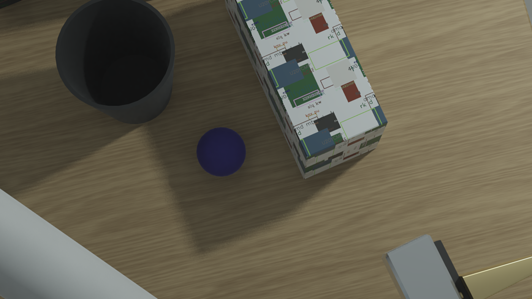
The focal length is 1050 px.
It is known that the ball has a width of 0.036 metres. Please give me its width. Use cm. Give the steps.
True size = 3.6 cm (from the question)
Answer: 3.6 cm
